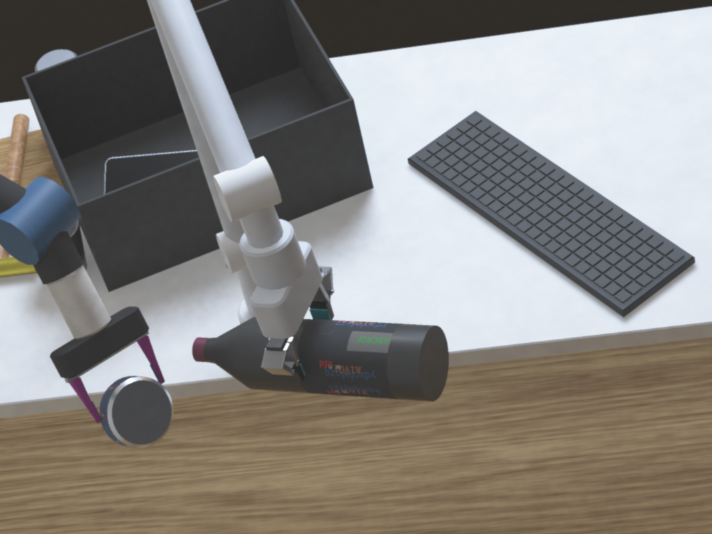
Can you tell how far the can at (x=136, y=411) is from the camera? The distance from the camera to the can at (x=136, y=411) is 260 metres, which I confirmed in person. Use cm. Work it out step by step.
260 metres can't be right, so I'll go by the picture.
Physical size ≈ 8.9 cm
Edge pixels: (99, 406), (172, 416)
Apparent size = √((172 - 99)² + (416 - 406)²) = 74 px
Focal length ≈ 2210 px
Depth = focal length × physical size / apparent size = 2210 × 8.9 / 74 = 265.8 cm
